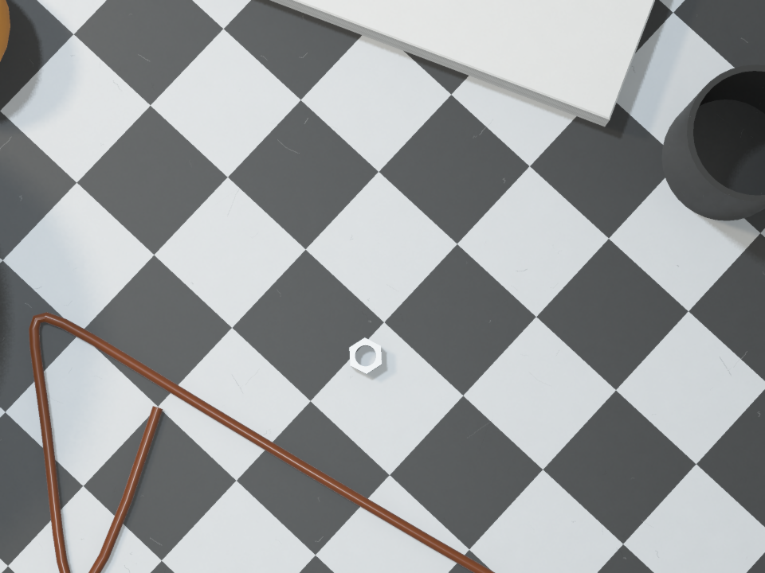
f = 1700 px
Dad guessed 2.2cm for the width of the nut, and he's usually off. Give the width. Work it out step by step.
Distance from the camera ~ 86.8 cm
Endpoints: (350, 355), (381, 355)
Size in pixels = 381 - 350 = 31 px
Real size = distance from the camera * size in pixels / focal length = 86.8 * 31 / 1700 = 1.6 cm
